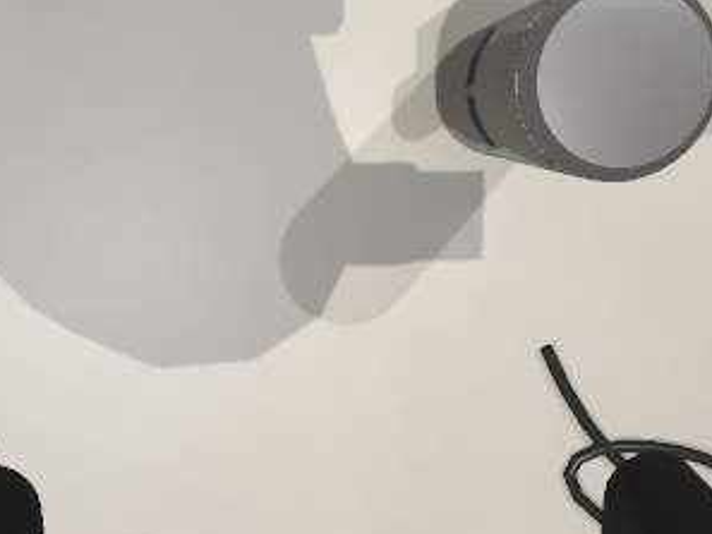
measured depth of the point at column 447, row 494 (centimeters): 35.8
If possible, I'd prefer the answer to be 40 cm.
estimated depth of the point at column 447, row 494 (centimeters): 35.8
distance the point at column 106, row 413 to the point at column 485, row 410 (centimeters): 17.3
